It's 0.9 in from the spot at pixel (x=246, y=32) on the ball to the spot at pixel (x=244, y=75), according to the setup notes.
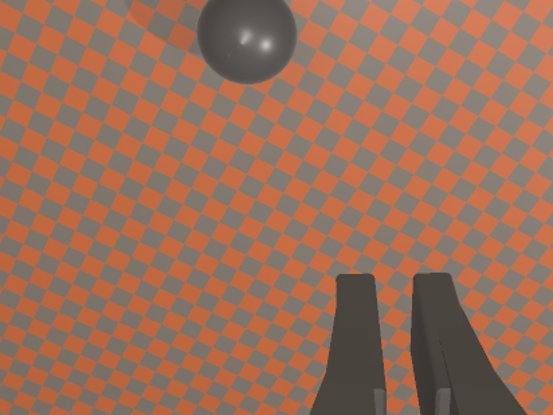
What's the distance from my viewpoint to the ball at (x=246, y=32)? 13 in
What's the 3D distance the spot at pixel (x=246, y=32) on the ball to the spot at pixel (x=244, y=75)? 0.9 in
